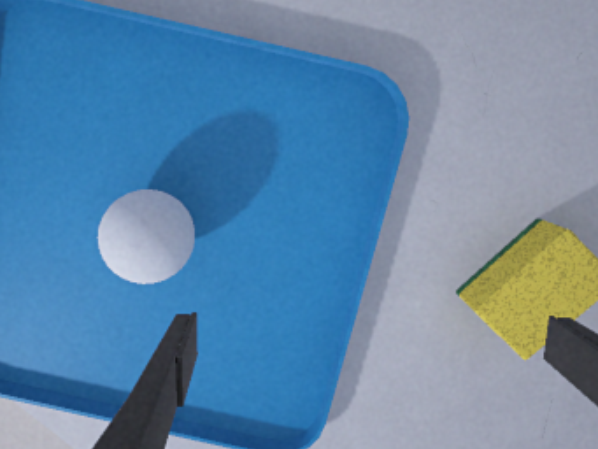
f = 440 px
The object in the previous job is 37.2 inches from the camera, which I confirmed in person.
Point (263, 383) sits 14.8 inches from the camera.
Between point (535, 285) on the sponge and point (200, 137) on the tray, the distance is 10.4 inches.
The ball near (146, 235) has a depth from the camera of 10.9 inches.
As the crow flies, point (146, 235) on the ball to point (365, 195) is 6.5 inches.
